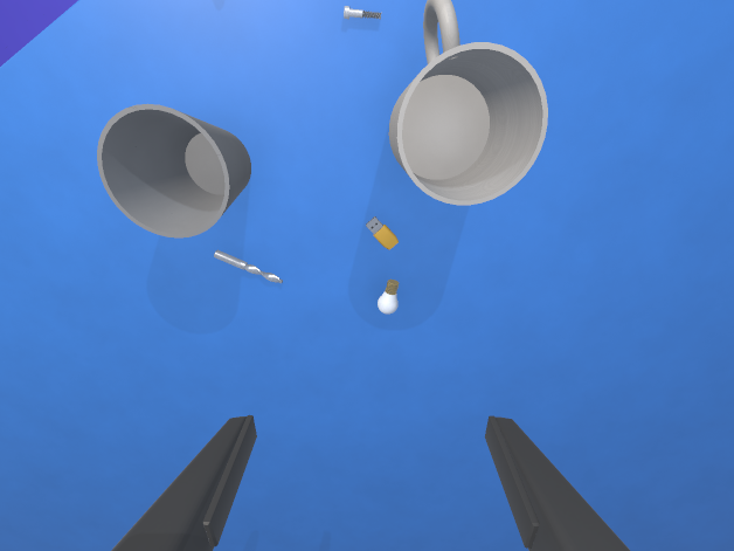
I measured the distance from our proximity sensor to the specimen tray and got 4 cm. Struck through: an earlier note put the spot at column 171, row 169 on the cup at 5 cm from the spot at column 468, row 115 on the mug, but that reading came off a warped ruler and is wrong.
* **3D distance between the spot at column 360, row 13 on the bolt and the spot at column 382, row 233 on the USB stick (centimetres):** 17
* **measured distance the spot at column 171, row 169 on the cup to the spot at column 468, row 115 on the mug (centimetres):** 25
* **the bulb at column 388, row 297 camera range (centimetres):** 33
